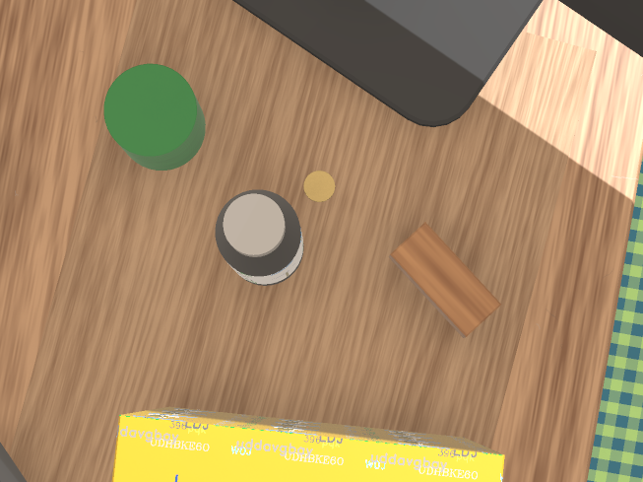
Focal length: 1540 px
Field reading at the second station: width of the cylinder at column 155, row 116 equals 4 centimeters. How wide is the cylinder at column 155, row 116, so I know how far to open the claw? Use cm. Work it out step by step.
Real size ≈ 4.0 cm (as stated)
No estimate is needed, so the answer is 4.0 cm.
